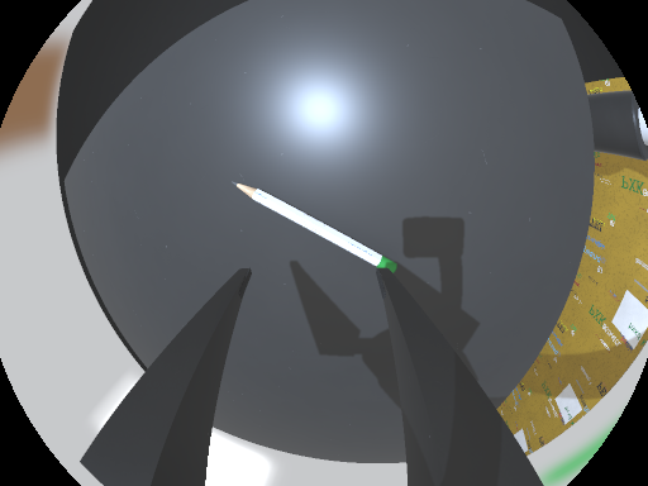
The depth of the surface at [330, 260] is 16 centimetres.
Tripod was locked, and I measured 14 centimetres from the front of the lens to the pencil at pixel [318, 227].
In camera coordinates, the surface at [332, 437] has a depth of 31 centimetres.
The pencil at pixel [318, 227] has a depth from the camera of 14 centimetres.
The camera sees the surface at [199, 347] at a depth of 6 centimetres.
